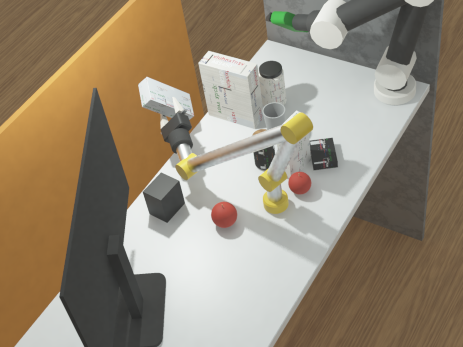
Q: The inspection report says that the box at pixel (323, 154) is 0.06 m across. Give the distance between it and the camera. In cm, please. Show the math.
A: True span ≈ 6.0 cm, as given
Endpoints: (310, 155), (335, 152)
Apparent span = √((335 − 310)² + (155 − 152)²) = 25 px
Focal length ≈ 810 px
Depth = focal length × true span ÷ apparent span = 810 × 6.0 ÷ 25 = 194.4 cm
